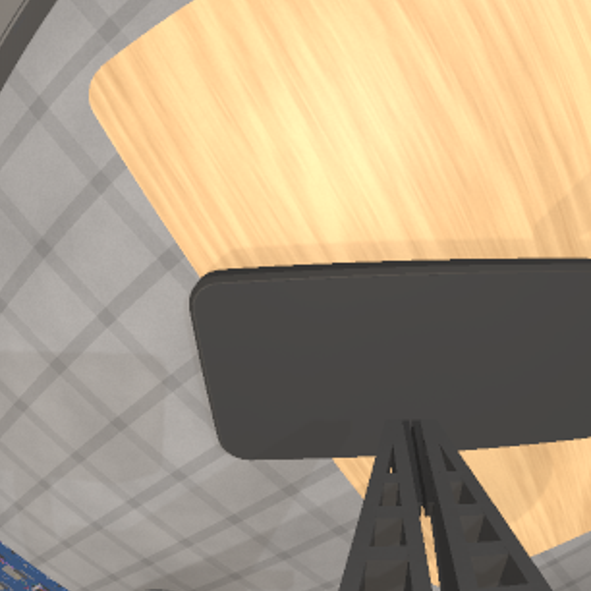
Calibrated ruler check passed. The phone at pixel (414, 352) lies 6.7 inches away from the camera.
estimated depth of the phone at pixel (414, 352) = 6.7 inches
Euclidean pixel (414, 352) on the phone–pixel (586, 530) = 6.6 inches
